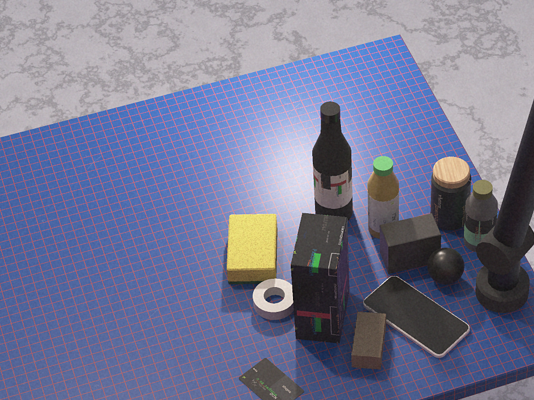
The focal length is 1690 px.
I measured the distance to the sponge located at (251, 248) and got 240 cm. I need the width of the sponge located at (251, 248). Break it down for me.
Depth = 240.0 cm, as given
Edges: (228, 249), (276, 249)
Span in the image = 276 - 228 = 48 px
Real span = depth * span in the image / focal length = 240.0 * 48 / 1690 = 6.8 cm
